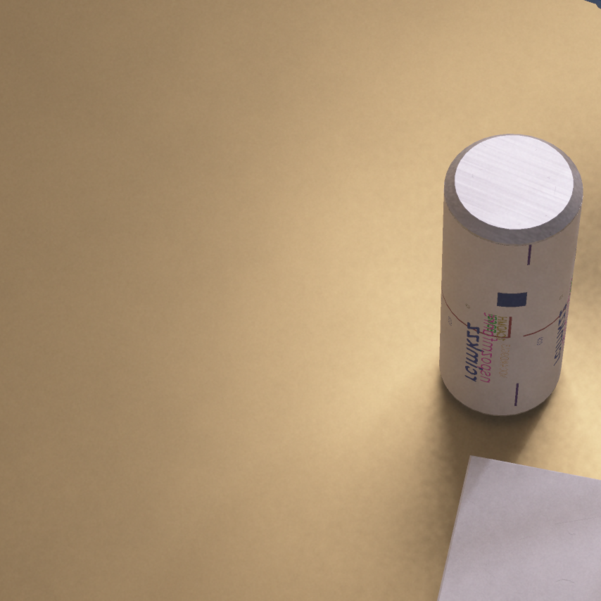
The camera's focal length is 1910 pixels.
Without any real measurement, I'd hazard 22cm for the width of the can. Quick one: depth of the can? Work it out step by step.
Actual size ~ 5.1 cm
Edge pixels: (442, 273), (572, 276)
Apparent size = sqrt((572 - 442)**2 + (276 - 273)**2) = 130 px
Distance from the camera = focal length * actual size / apparent size = 1910 * 5.1 / 130 = 74.9 cm
